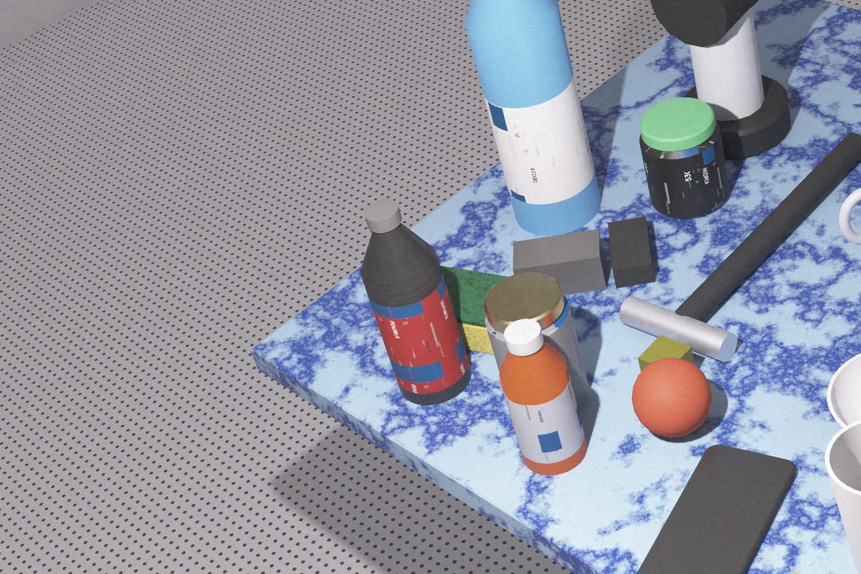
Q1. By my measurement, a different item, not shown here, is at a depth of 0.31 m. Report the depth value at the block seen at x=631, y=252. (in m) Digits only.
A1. 1.61

